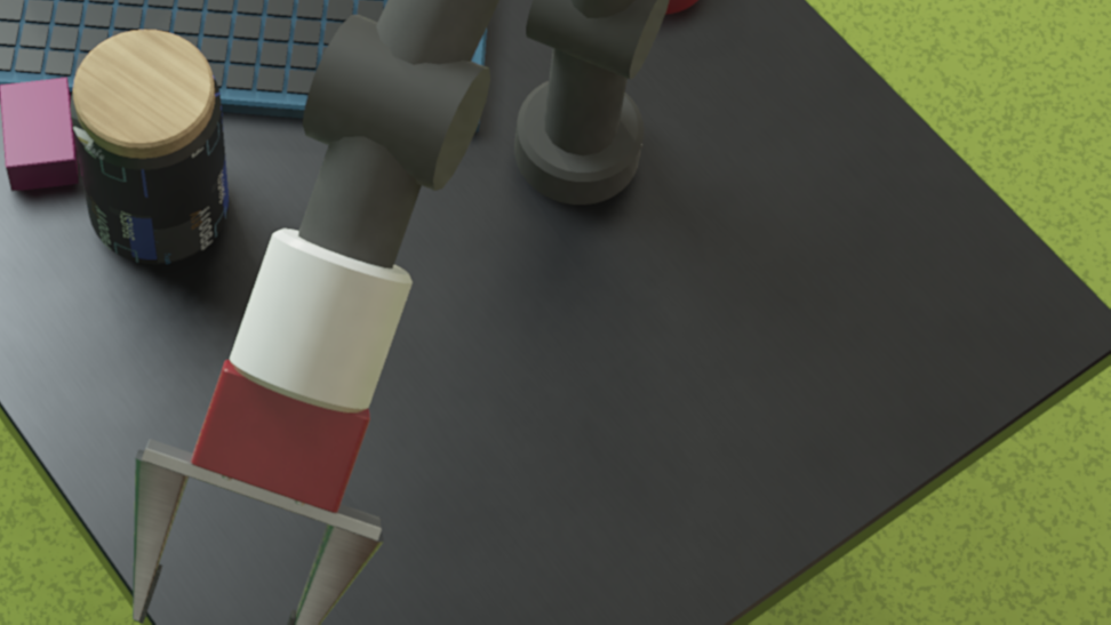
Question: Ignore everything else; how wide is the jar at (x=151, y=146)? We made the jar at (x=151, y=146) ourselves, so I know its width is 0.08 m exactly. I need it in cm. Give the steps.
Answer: Actual size = 8.0 cm (given)
So the width is 8.0 cm.
